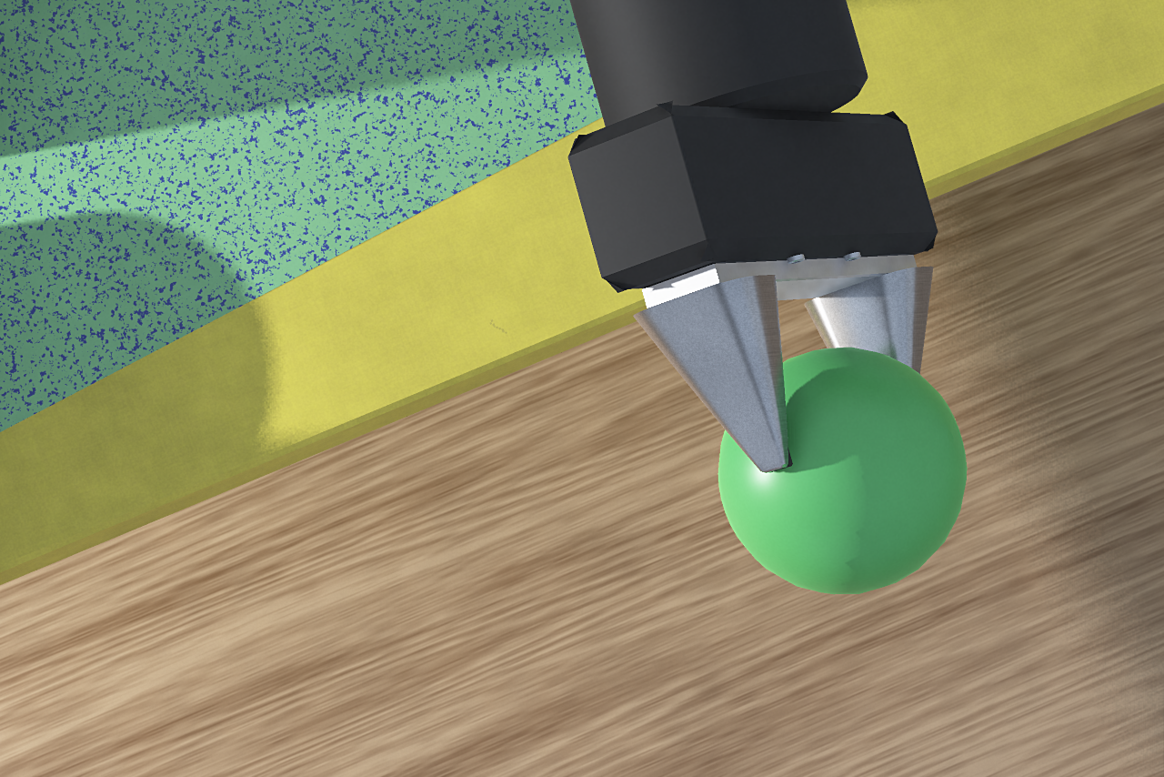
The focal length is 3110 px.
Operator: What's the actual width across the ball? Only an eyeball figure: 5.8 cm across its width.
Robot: 6.5 cm.
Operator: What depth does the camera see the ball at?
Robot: 80.8 cm.
